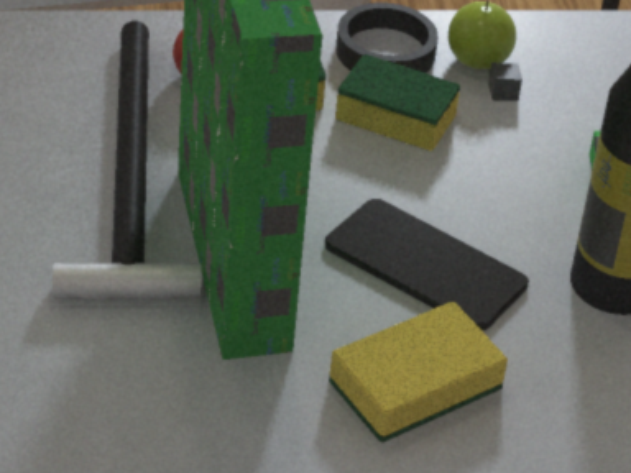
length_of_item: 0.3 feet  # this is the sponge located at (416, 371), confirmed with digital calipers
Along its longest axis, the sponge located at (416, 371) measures 0.3 feet.
